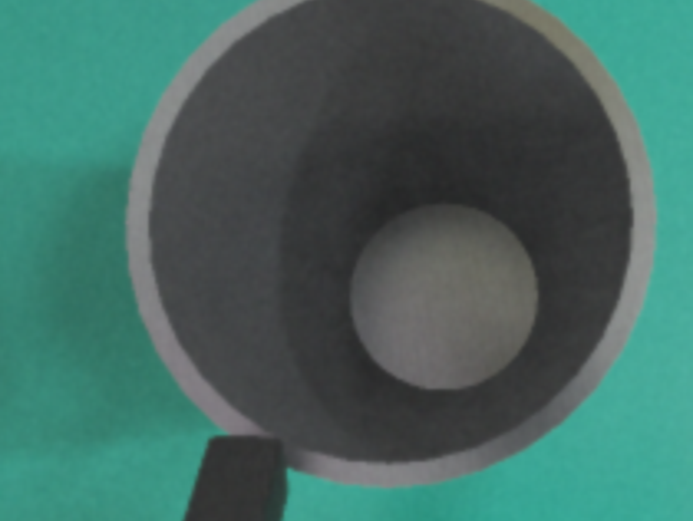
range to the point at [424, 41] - 16.3 centimetres
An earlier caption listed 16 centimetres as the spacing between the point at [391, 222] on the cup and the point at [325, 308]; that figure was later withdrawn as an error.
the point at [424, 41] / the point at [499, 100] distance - 2 centimetres
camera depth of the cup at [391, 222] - 25 centimetres
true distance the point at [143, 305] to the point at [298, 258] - 6.7 centimetres
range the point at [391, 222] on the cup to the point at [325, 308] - 3.3 centimetres
